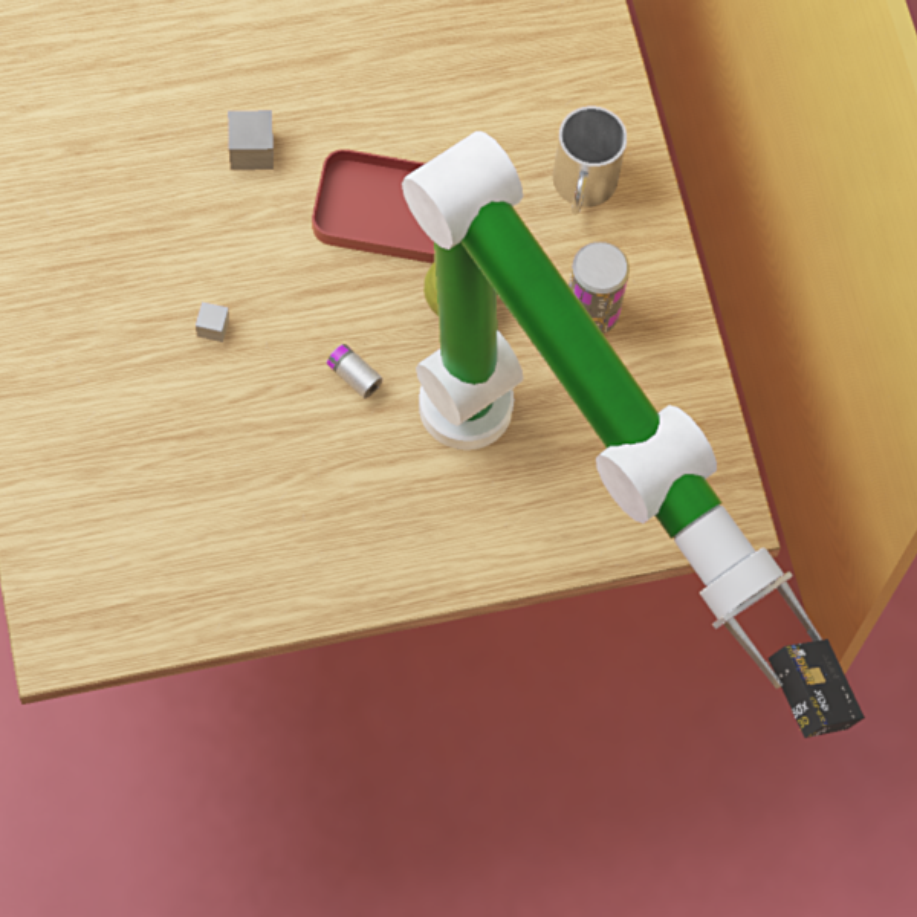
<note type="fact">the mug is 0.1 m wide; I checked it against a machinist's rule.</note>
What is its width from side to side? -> 0.1 m
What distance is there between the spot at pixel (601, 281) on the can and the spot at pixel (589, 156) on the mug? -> 0.33 m
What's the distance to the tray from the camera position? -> 4.03 m
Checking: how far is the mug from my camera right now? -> 4.09 m
